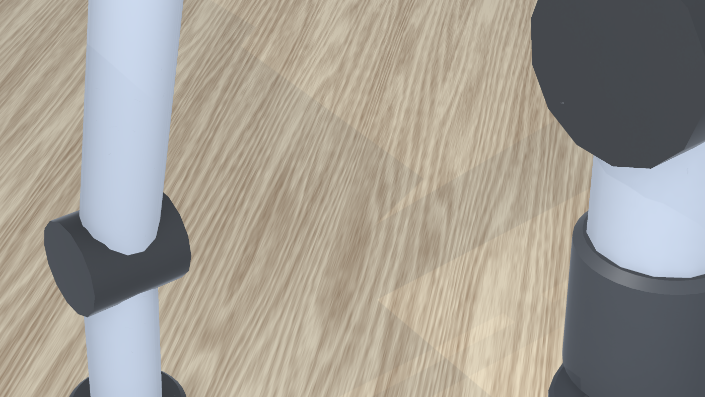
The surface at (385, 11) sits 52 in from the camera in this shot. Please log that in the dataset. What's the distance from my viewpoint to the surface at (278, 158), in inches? The camera is 42.5 in from the surface at (278, 158).
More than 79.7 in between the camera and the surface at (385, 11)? no
